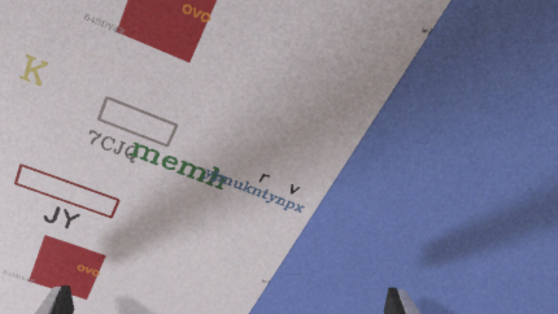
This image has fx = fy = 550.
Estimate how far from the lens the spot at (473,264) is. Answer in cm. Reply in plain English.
16.3 centimeters or so.
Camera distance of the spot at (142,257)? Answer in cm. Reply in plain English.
Maybe 15.4 centimeters.
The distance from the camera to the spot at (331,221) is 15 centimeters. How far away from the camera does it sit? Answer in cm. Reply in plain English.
You said it's 15 centimeters.
